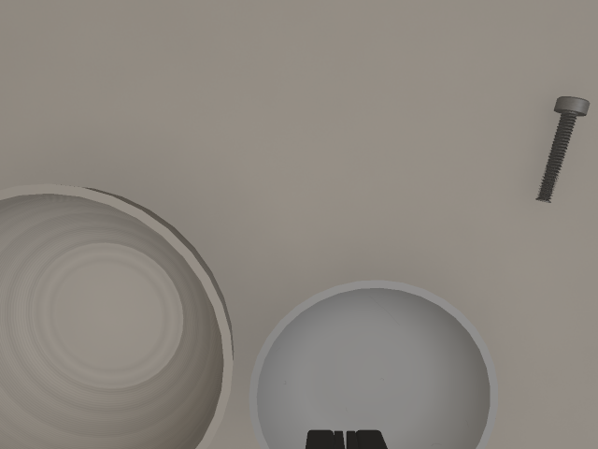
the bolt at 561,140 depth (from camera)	189 mm
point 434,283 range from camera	205 mm
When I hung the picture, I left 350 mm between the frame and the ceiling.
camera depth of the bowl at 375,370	206 mm
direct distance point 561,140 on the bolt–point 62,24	197 mm
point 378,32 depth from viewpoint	191 mm
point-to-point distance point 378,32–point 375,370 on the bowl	136 mm
